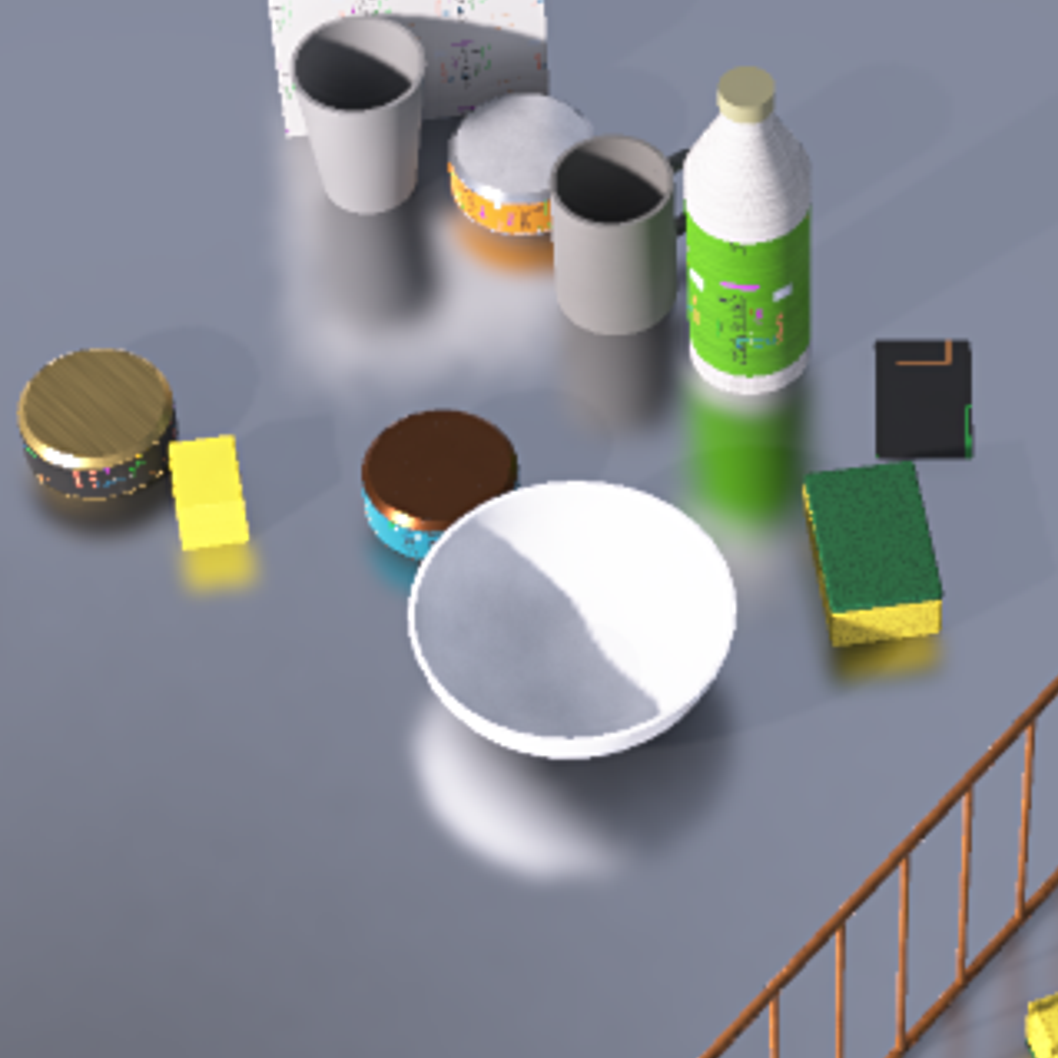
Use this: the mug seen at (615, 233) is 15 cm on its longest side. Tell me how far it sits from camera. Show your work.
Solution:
True size ~ 15.0 cm (as stated)
Edges: (620, 137), (620, 333)
Size in the image = 333 - 137 = 196 px
Focal length ~ 4850 px
Depth = focal length * true size / size in the image = 4850 * 15.0 / 196 = 371.2 cm
